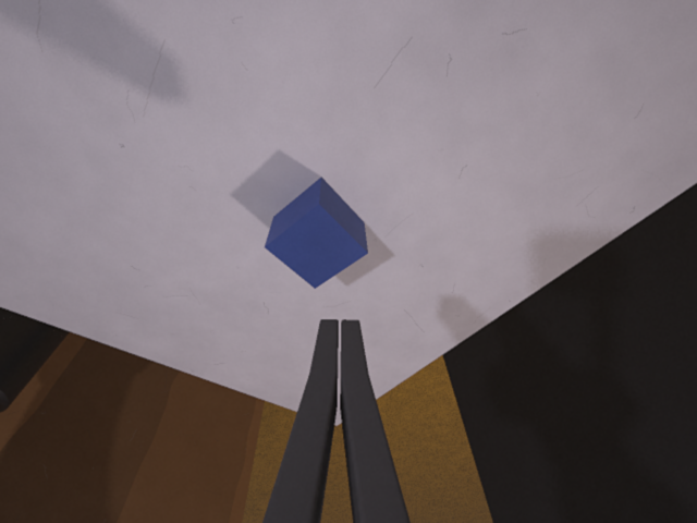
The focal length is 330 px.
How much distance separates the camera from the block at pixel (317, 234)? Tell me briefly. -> 20.9 cm, roughly.
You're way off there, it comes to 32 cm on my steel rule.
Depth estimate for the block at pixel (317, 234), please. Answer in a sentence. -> I'll go with the given 32 cm.
